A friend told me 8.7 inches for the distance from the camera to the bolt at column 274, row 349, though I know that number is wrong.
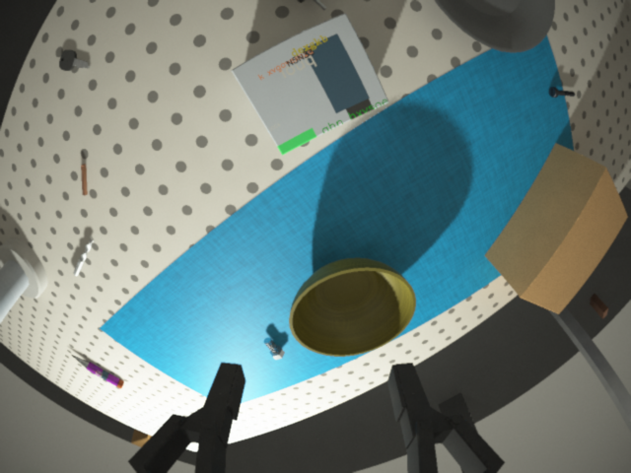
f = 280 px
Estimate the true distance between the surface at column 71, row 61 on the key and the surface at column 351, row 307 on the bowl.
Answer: 14.8 inches
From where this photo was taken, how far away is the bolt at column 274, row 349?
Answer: 12.9 inches
